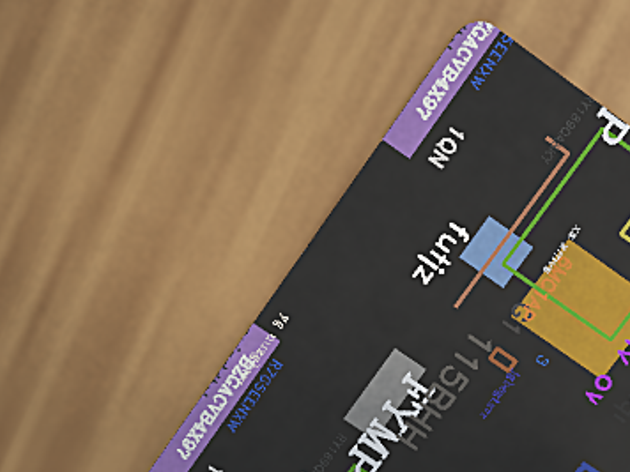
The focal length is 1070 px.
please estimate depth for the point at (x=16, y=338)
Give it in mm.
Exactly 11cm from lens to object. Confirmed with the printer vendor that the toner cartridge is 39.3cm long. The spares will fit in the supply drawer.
110 mm
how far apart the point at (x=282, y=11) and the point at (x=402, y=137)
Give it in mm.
17 mm
